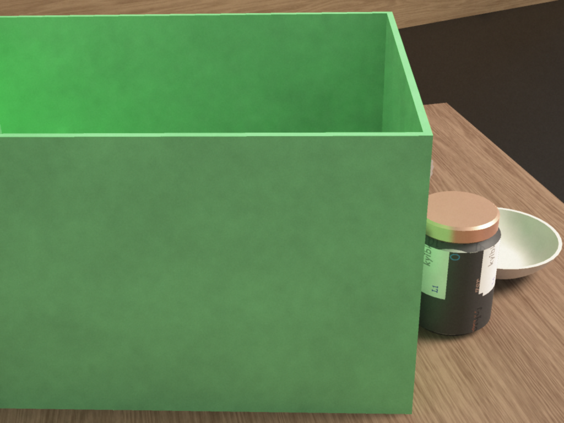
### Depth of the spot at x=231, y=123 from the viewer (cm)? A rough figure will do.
78 cm

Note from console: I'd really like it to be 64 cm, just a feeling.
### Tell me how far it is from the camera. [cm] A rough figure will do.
78 cm

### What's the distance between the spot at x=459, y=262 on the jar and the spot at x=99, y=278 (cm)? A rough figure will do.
27 cm

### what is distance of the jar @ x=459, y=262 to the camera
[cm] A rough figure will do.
61 cm

